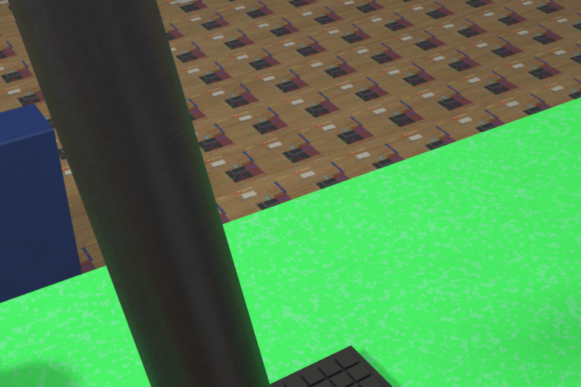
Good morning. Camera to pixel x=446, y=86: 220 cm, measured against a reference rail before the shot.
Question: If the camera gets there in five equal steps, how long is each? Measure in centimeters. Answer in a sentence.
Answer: Going by the figure you gave, it's 44 cm.

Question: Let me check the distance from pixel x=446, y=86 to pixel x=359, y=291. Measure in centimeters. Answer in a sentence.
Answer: I get 150.7 cm.

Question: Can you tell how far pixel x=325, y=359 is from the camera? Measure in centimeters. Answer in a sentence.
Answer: It's 68.5 cm away.

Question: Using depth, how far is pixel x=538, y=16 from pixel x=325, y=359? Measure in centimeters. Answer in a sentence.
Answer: It comes to 201.3 cm.

